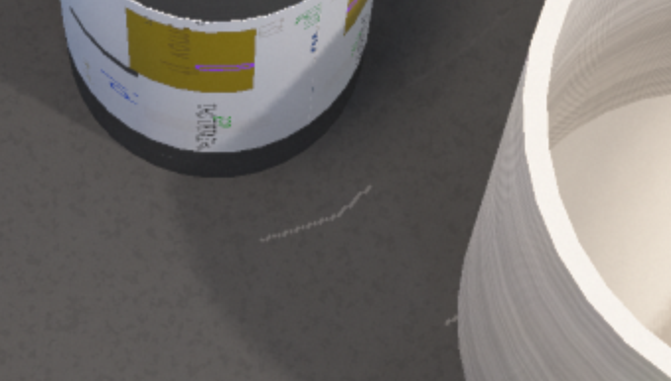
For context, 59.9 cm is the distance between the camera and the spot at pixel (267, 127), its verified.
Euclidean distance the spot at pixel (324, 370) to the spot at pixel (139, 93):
7 cm.
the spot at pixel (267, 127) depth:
59.9 cm.
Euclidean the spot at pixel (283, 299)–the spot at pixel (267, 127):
4 cm.
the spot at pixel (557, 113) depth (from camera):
59.8 cm.
